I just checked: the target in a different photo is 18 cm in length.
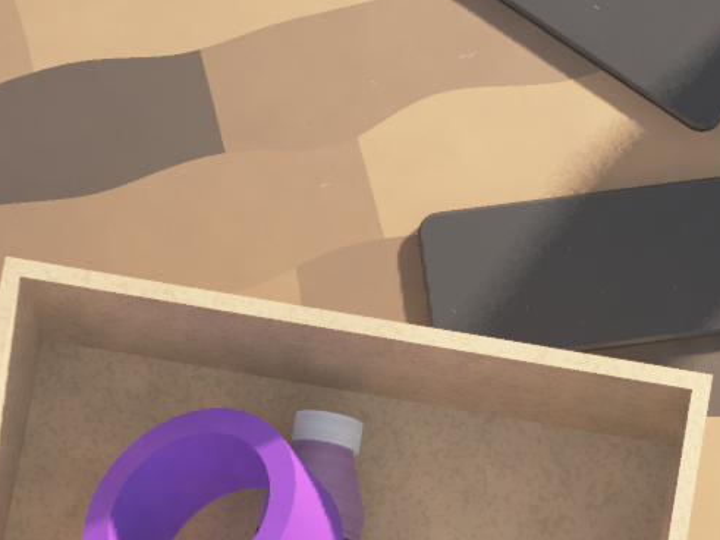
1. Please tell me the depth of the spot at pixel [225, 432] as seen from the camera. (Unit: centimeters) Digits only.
175
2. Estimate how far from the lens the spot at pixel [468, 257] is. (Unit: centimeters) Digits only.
185
